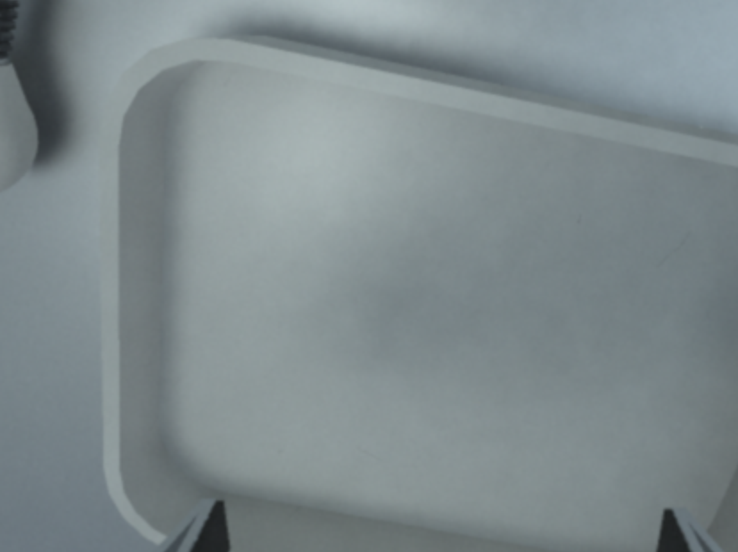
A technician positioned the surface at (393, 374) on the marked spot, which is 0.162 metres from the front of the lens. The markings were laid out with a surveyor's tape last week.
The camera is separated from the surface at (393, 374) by 0.162 metres.
